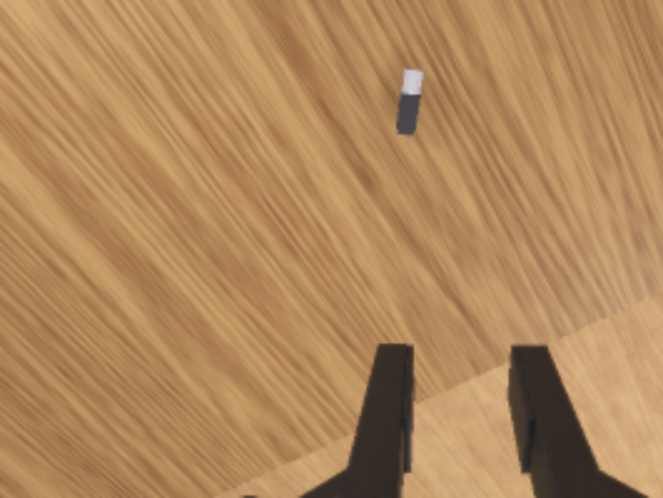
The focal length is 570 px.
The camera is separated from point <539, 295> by 441 mm.
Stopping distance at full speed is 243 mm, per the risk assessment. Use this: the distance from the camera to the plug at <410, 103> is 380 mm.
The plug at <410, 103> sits 380 mm from the camera.
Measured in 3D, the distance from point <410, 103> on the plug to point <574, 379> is 1092 mm.
